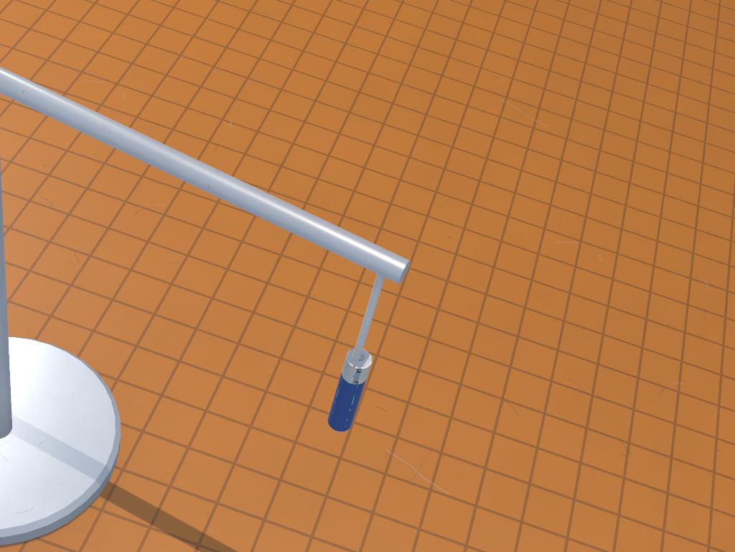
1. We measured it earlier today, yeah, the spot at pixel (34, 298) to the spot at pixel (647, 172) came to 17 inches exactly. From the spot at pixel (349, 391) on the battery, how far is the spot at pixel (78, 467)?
7.7 inches
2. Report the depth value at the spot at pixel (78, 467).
22 inches
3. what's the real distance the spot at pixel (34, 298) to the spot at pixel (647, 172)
17 inches
